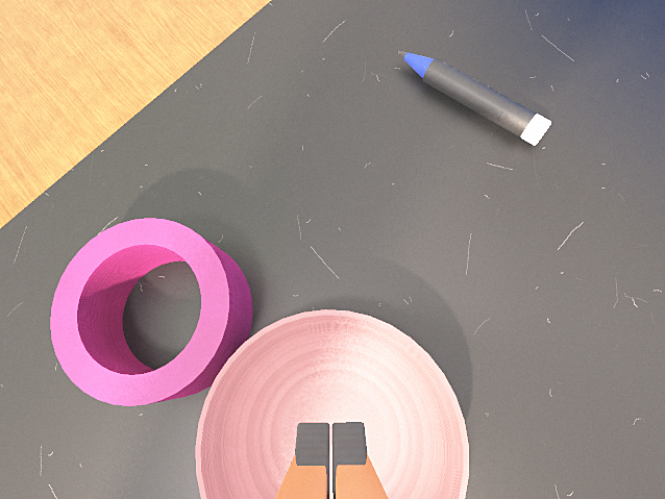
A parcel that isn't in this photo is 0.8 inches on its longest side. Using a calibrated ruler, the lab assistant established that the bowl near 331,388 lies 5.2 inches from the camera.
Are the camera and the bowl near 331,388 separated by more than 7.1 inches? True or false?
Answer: False
